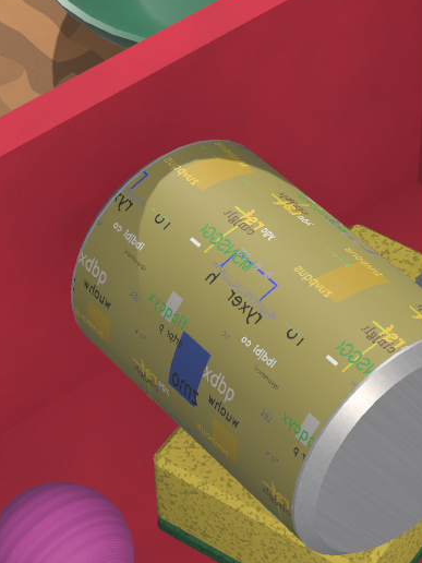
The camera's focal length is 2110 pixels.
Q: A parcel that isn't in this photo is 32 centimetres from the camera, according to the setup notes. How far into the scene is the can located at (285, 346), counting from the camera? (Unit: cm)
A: approx. 55.6 centimetres
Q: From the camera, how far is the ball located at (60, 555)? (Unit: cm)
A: approx. 59.2 centimetres
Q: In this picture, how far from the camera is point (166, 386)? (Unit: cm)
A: approx. 58.7 centimetres
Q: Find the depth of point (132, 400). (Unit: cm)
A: approx. 67.6 centimetres
